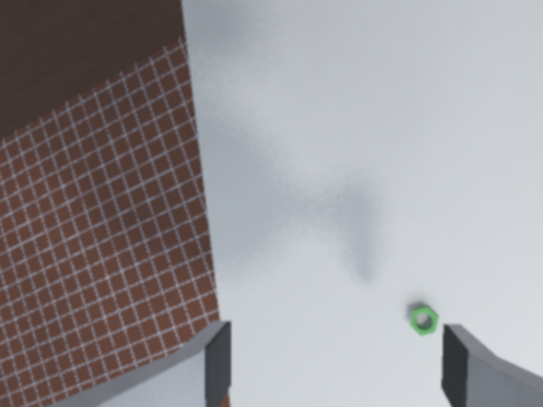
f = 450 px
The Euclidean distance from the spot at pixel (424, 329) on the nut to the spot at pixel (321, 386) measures 6.5 centimetres.
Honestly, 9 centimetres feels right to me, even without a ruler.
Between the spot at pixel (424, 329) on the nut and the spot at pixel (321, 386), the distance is 6.5 centimetres.
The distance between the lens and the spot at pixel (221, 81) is 26.9 centimetres.
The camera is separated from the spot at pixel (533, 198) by 19.8 centimetres.
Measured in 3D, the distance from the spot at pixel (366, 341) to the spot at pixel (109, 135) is 19.9 centimetres.
